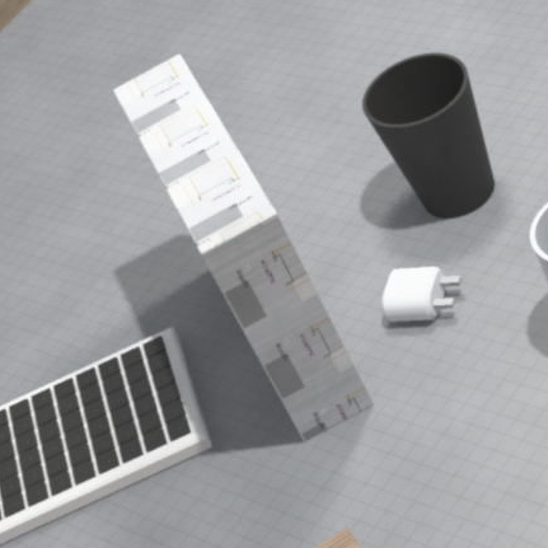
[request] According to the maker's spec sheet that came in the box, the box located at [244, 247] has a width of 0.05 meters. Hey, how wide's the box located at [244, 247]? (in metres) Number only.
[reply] 0.05
